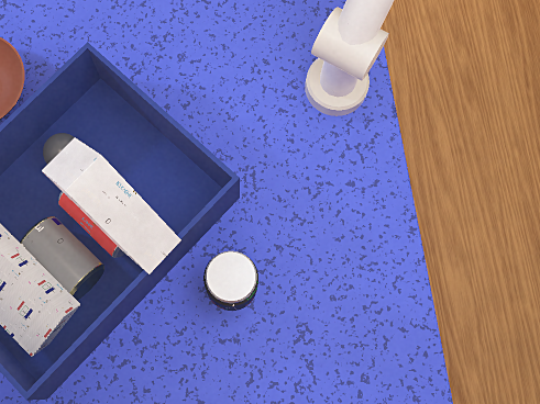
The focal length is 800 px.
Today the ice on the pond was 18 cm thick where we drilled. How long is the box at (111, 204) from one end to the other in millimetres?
192 mm
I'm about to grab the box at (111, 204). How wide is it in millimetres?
64 mm
